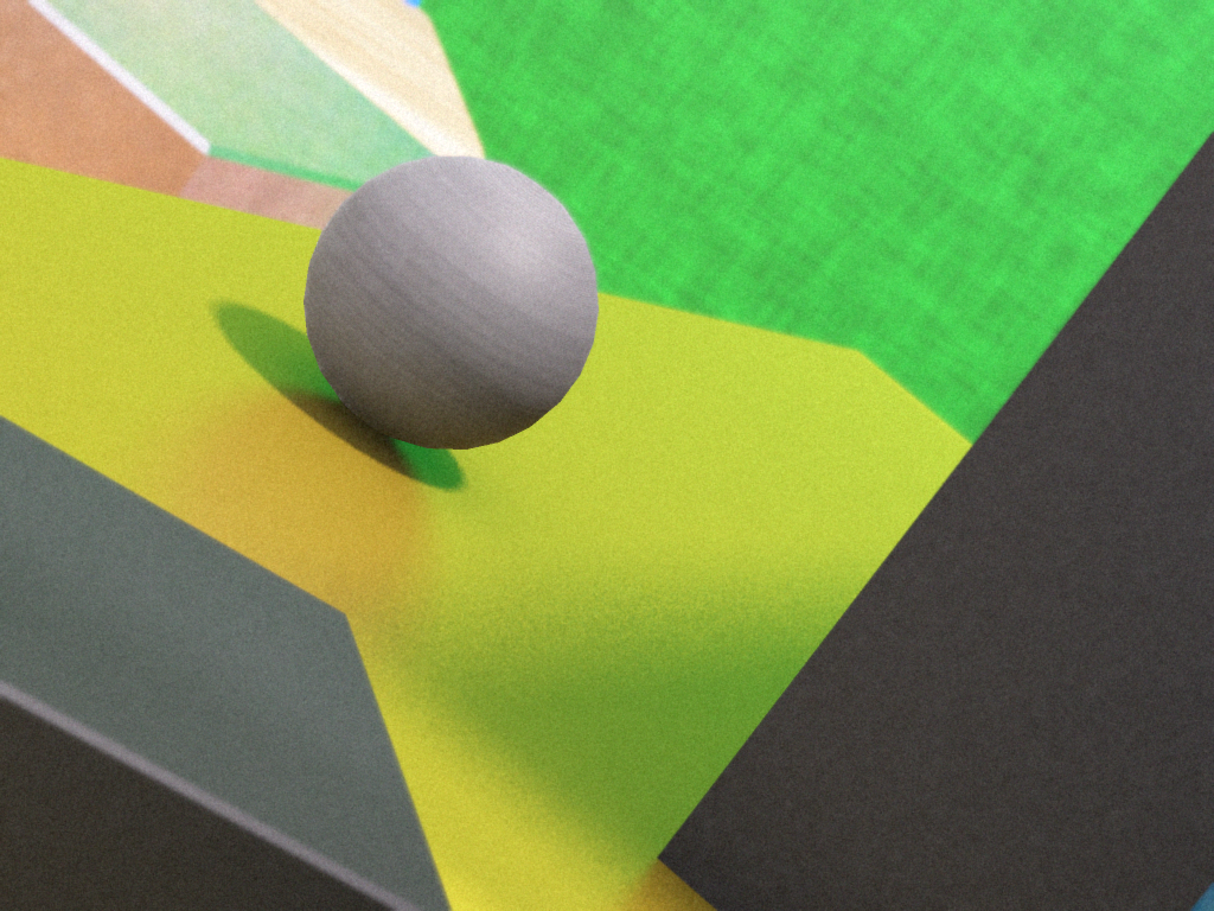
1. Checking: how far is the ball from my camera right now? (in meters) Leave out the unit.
0.55
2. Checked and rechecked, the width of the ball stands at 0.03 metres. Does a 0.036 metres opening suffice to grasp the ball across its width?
yep
